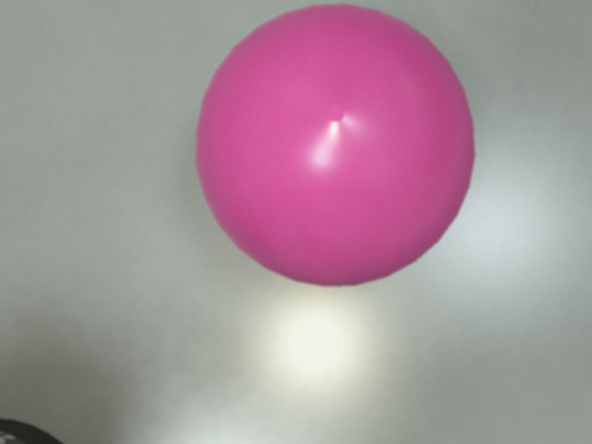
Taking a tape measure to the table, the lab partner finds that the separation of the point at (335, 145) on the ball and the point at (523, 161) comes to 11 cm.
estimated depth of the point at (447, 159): 19 cm
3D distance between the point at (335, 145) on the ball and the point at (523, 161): 11 cm
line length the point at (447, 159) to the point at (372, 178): 2 cm
